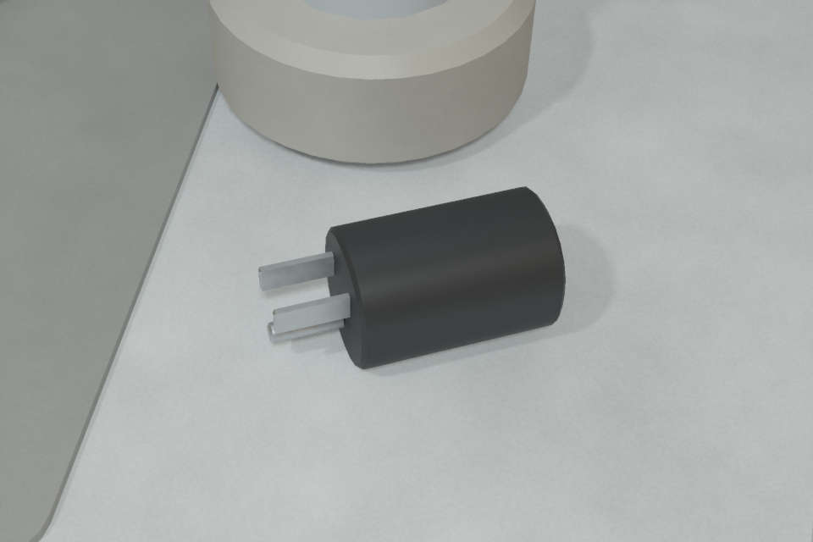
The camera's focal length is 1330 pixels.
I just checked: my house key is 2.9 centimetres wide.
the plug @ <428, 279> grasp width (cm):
3.2
